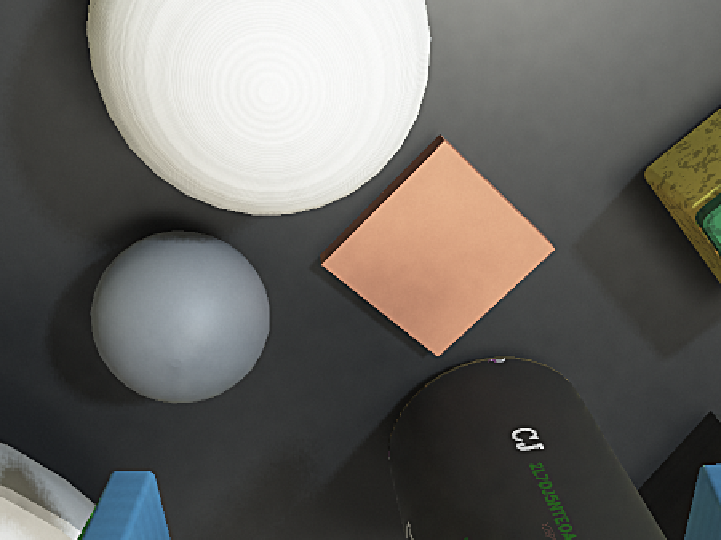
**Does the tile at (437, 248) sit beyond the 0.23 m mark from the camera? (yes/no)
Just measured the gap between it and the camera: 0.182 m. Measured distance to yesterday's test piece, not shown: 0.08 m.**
no

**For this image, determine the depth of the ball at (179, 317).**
0.151 m

